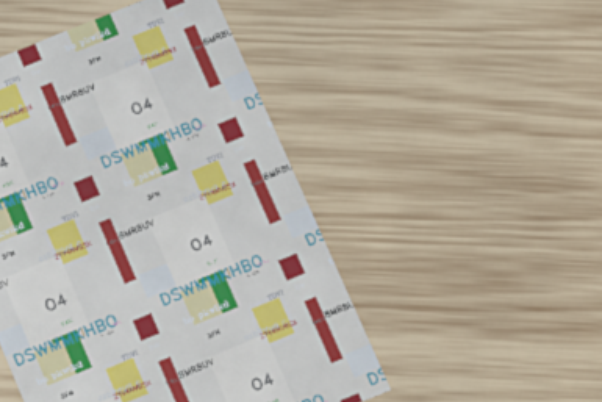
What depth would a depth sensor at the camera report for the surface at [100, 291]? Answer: Approx. 2.28 metres.
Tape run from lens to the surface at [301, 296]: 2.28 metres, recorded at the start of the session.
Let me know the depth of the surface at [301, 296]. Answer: 2.28 metres.
